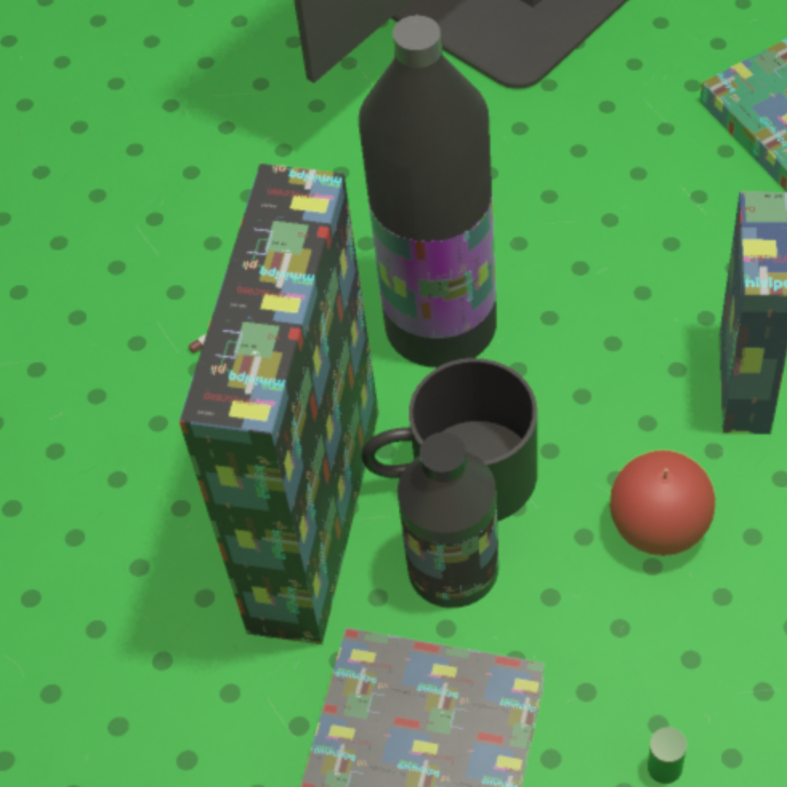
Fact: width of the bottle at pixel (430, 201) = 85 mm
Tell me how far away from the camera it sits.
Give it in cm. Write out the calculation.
Physical span = 8.5 cm (given)
Edge pixels: (368, 198), (491, 184)
Span in the image = sqrt((491 - 368)^2 + (198 - 184)^2) = 124 px
Focal length: about 1800 px
Distance from the camera = focal length * physical span / span in the image = 1800 * 8.5 / 124 = 123.4 cm
